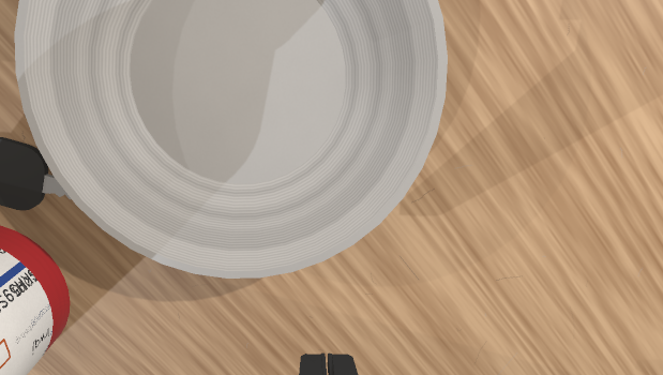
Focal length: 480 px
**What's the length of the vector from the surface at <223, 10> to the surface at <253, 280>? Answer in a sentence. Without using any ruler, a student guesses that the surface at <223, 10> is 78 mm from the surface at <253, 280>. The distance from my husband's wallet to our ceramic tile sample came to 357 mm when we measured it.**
It comes to 108 mm.

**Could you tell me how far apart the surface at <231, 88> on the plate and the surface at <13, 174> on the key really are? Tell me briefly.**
Roughly 94 mm in a straight line.

